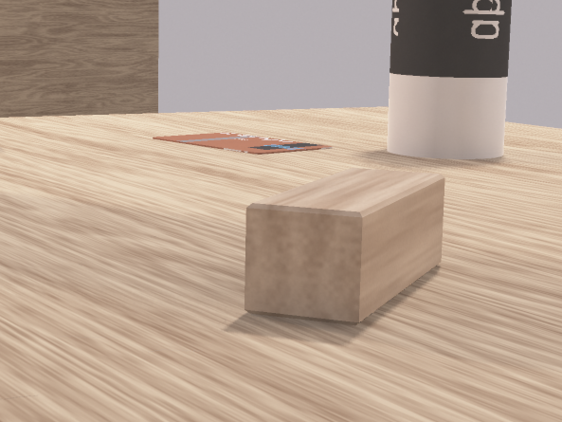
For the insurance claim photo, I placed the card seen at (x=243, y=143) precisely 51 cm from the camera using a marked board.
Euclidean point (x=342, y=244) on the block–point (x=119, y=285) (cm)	5.3
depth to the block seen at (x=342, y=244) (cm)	22
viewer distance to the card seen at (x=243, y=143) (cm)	51
